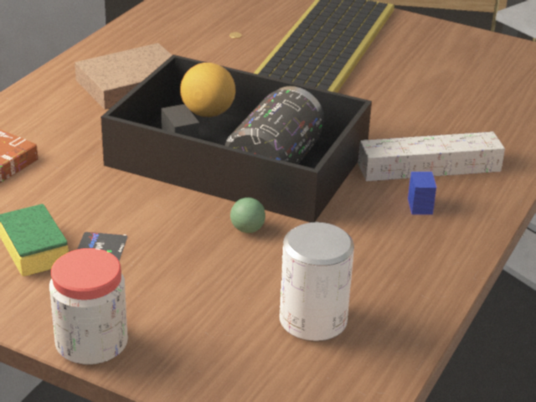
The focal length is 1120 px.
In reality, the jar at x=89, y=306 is 7.3cm wide.
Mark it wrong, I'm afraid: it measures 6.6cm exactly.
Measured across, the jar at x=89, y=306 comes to 6.6cm.
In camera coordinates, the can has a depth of 103.8cm.
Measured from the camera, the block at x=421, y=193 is 125.3cm away.
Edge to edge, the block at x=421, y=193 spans 3cm.
